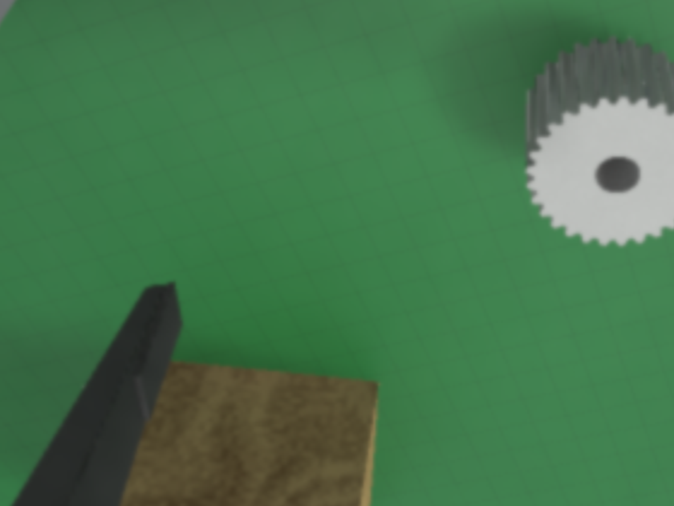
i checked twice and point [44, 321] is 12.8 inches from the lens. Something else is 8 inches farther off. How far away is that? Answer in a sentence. Going by the figure you gave, it's 20.8 inches.
